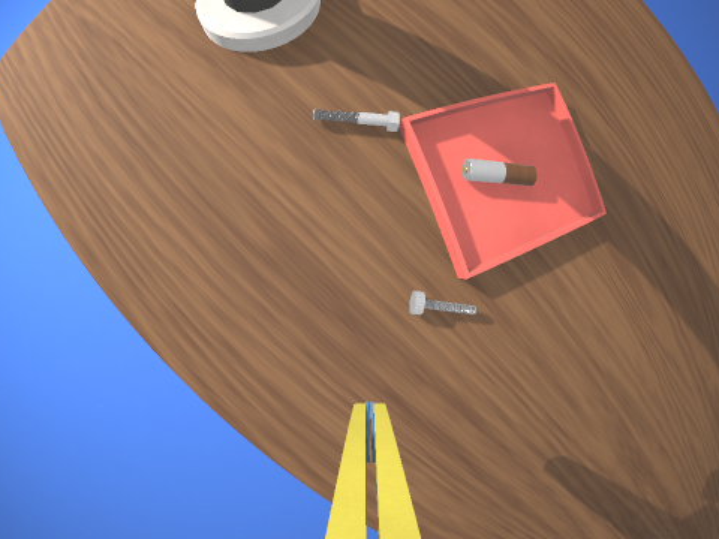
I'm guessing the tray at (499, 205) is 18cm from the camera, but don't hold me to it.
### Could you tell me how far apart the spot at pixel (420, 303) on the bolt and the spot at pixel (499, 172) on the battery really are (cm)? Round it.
approximately 10cm

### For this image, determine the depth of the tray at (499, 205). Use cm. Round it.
approximately 23cm

